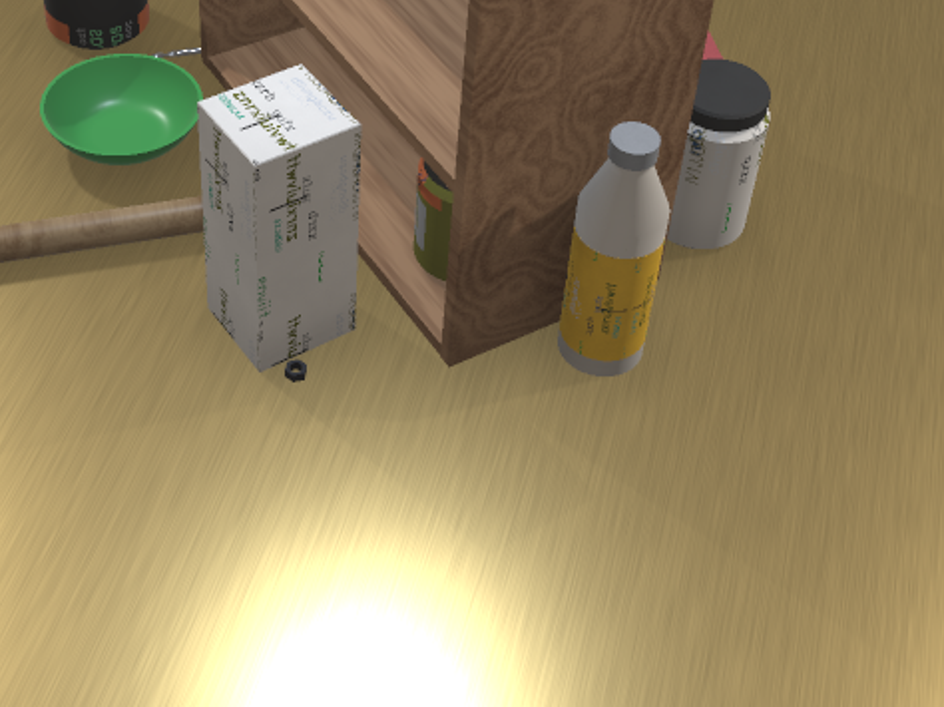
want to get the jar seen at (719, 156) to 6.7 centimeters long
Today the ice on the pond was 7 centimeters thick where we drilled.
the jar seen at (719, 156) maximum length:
13.1 centimeters
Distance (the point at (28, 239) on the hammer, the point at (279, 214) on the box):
22.3 centimeters
